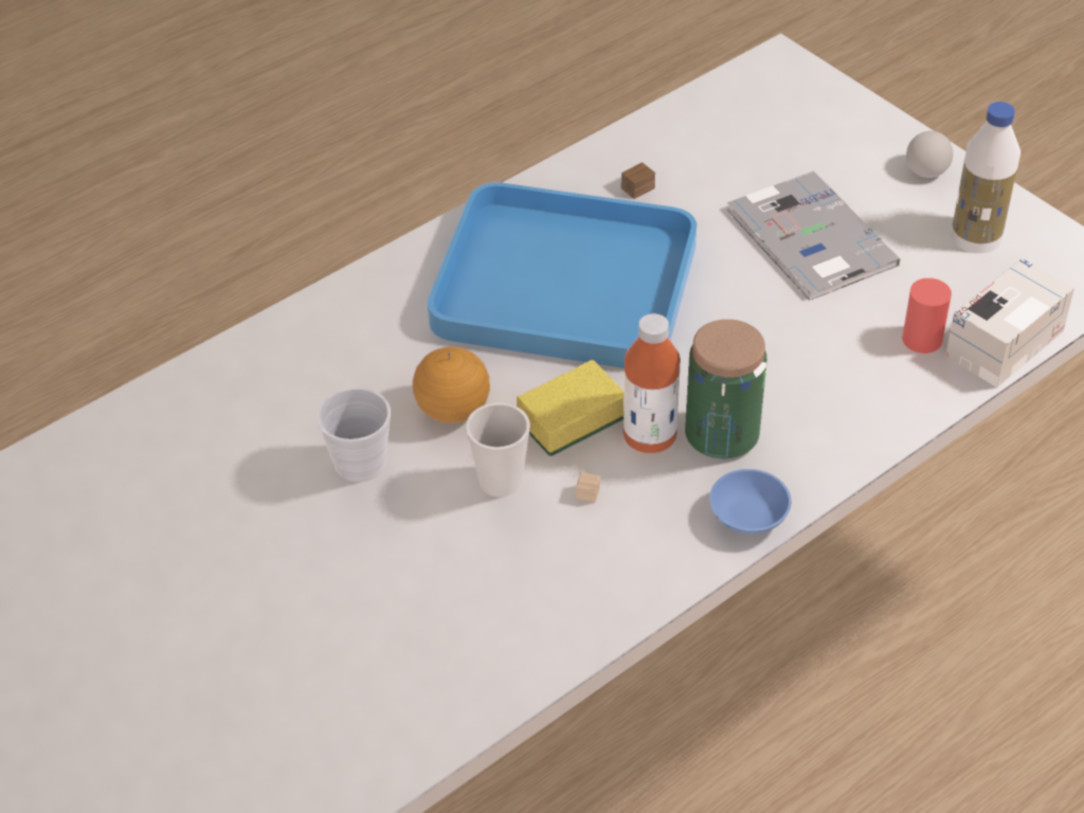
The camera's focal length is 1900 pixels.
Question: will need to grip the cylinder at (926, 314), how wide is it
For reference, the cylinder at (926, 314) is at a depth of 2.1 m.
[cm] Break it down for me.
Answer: Distance = 210.0 cm (your figure)
Endpoints: (906, 312), (946, 319)
Span in pixels = sqrt((946 - 906)^2 + (319 - 312)^2) = 41 px
Physical span = distance * span in pixels / focal length = 210.0 * 41 / 1900 = 4.5 cm
